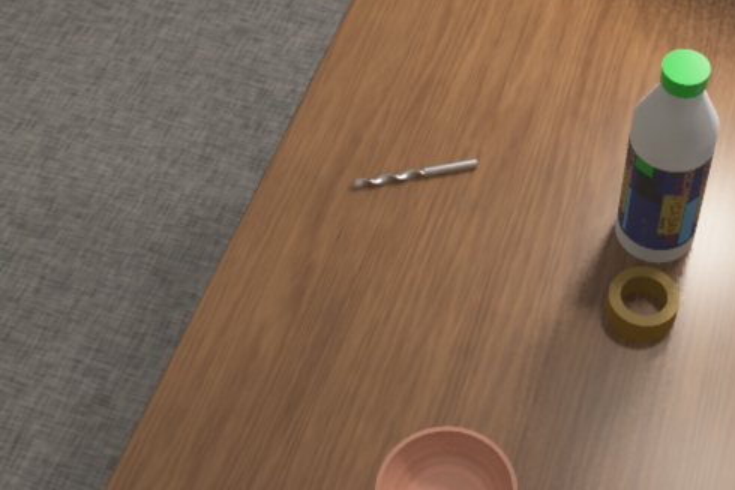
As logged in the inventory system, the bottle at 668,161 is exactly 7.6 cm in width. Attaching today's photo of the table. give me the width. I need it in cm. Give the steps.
Real size = 7.6 cm (as stated)
Answer: 7.6 cm
